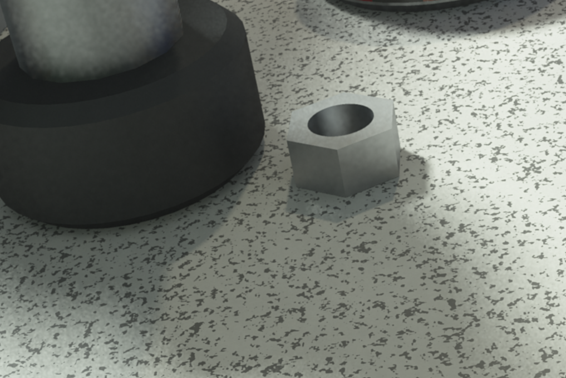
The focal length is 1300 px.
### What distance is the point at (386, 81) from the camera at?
14.3 inches from the camera.

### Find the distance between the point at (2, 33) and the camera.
About 17.6 inches.

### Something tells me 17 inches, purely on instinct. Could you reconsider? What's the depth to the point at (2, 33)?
17.6 inches or so.

